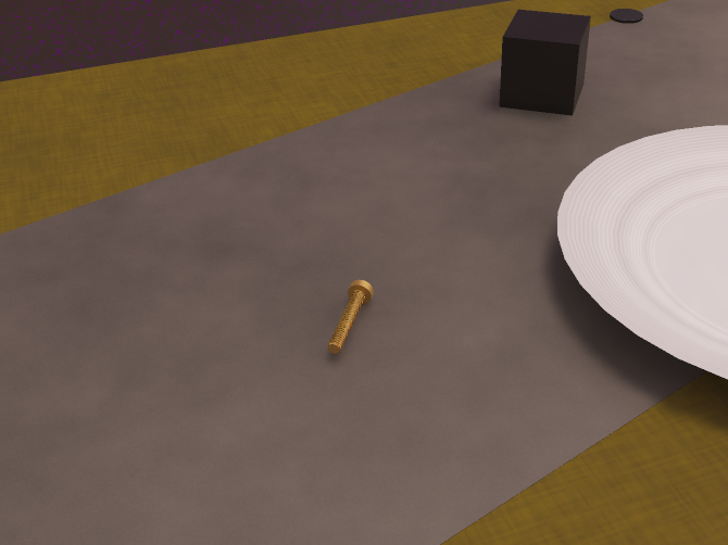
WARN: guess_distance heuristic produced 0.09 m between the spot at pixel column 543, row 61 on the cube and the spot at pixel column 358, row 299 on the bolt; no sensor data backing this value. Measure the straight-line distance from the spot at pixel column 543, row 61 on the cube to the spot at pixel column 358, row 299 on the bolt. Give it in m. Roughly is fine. 0.19
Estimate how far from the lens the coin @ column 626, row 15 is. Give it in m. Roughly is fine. 0.59
